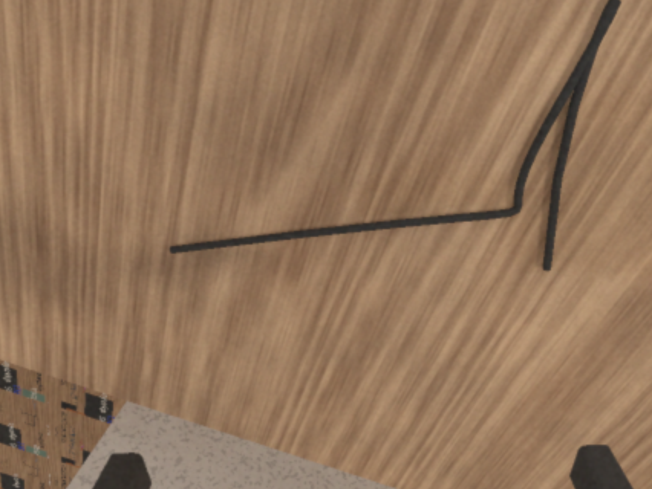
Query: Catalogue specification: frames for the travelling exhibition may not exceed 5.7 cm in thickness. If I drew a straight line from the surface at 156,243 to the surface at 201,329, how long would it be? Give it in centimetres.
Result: 5.4 cm.
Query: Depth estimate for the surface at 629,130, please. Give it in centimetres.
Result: 18.4 cm.
